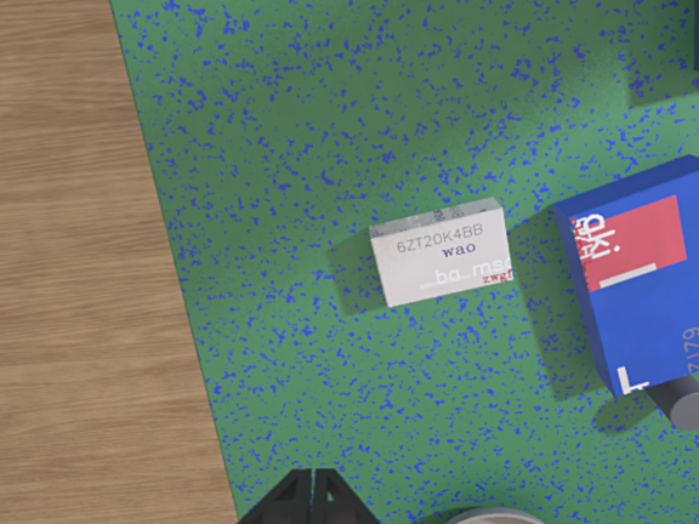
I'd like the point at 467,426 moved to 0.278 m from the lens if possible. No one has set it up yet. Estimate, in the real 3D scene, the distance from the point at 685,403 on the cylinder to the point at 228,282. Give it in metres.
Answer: 0.287 m
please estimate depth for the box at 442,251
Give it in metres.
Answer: 0.302 m
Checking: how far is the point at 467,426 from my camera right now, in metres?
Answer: 0.378 m
